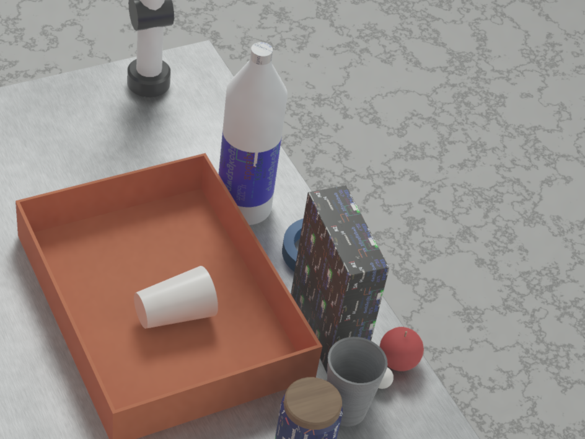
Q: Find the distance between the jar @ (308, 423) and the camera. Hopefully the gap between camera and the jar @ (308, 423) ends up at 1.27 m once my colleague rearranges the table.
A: Somewhere near 1.61 m.
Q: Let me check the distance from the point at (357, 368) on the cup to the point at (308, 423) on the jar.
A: It comes to 0.15 m.
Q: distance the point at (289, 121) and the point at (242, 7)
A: Roughly 0.46 m in a straight line.
